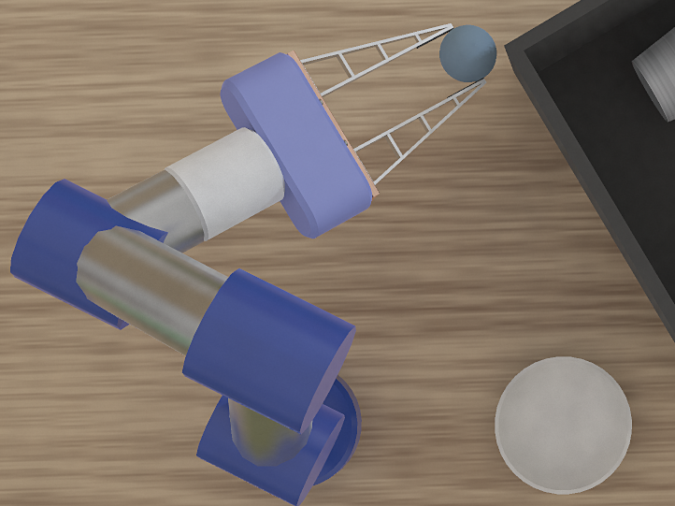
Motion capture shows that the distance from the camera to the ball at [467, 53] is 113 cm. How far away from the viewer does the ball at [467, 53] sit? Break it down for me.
Distance ≈ 113.0 cm (given)
No estimate is needed, so the answer is 113.0 cm.
